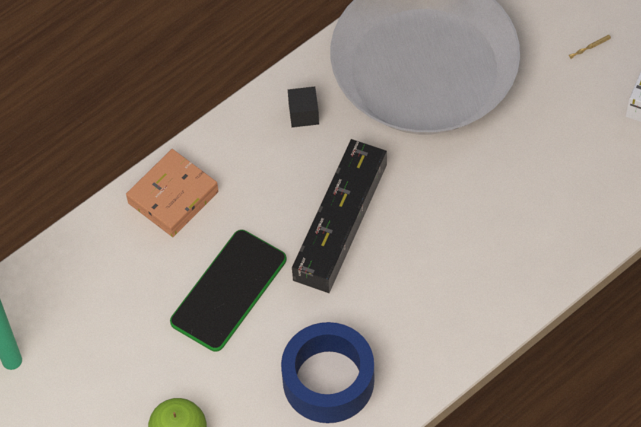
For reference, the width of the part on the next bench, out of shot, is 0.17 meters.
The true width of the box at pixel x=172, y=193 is 0.1 meters.
